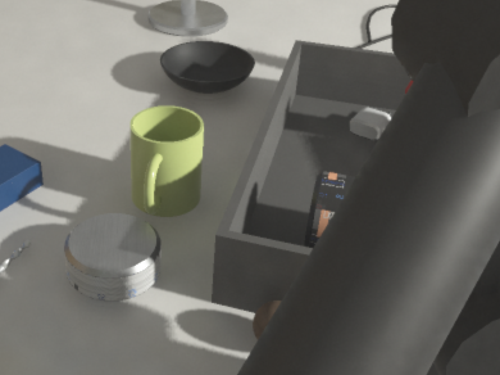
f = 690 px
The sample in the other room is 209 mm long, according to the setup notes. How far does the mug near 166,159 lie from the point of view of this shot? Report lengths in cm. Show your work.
Actual span ≈ 11.2 cm
Endpoints: (166, 105), (166, 216)
Span in pixels = 216 - 105 = 111 px
Distance = focal length × actual span / span in pixels = 690 × 11.2 / 111 = 69.6 cm
